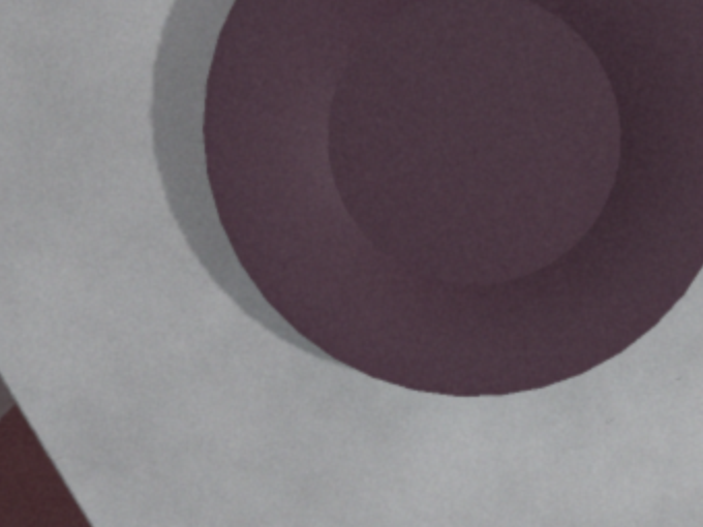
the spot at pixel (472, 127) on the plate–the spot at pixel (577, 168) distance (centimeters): 3.5
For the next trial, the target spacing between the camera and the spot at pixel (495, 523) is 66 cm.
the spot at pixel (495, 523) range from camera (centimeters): 36.7
